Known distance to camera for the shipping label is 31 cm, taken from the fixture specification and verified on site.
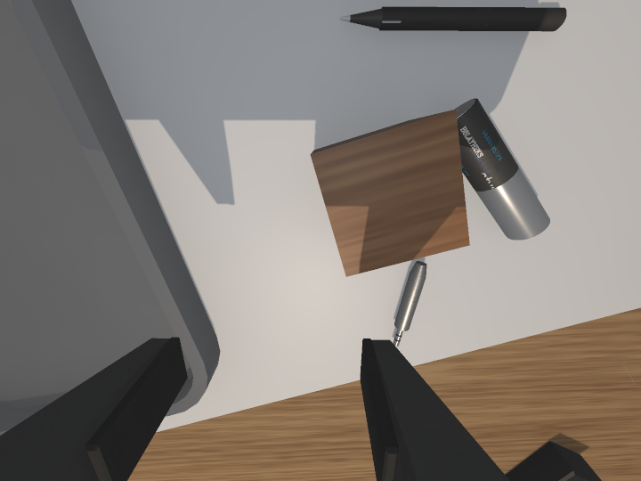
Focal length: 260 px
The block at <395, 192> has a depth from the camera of 8.5 cm.
